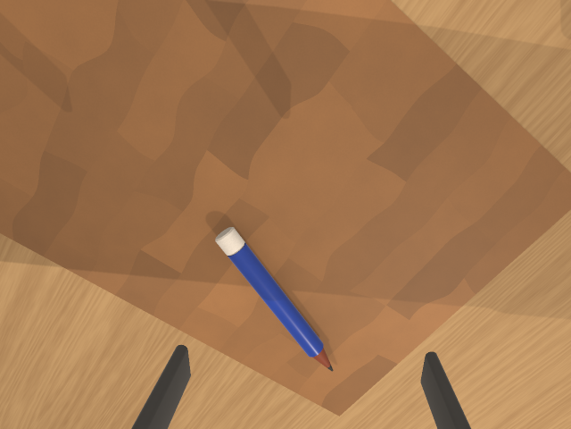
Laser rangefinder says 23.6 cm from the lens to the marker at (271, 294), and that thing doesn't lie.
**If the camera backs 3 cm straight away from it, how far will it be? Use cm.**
26.6 cm

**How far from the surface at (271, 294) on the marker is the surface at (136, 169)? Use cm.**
12 cm

